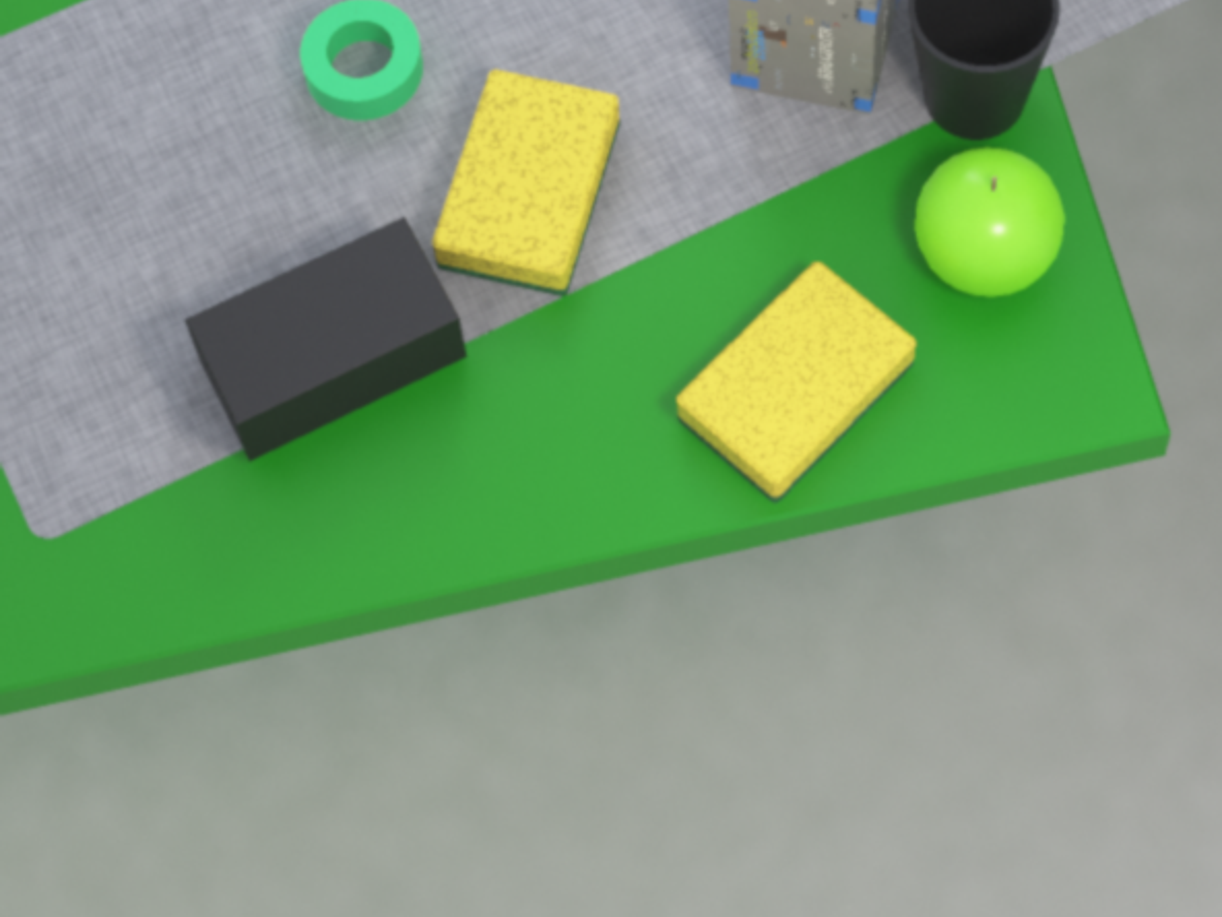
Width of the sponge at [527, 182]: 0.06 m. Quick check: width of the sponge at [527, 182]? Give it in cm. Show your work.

Actual size = 6.0 cm (from the question)
No estimate is needed, so the answer is 6.0 cm.
